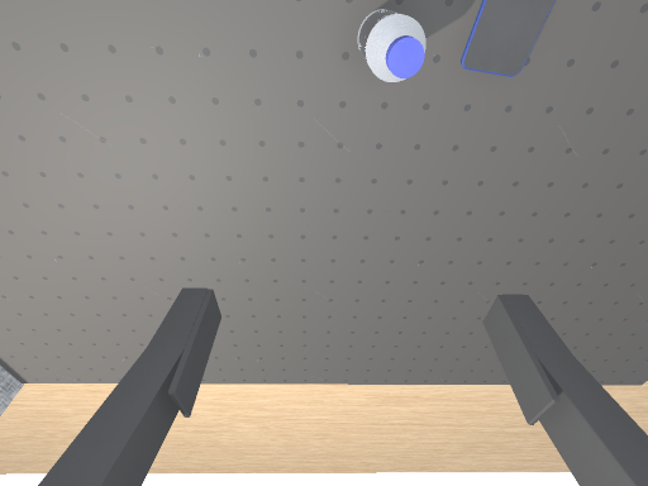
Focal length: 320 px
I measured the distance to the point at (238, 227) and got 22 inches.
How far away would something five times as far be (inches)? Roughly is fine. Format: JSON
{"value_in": 110}
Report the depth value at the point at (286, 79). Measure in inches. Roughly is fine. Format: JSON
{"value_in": 16}
